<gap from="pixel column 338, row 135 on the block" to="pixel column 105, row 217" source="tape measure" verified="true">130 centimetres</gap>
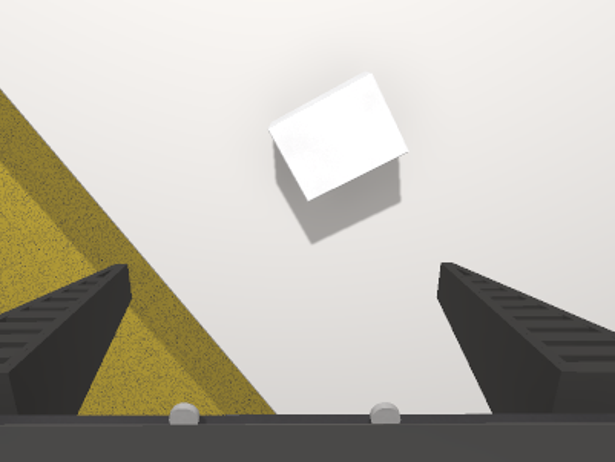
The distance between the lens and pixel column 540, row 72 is 27.9 centimetres.
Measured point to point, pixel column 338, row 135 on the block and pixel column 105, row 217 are 130 centimetres apart.
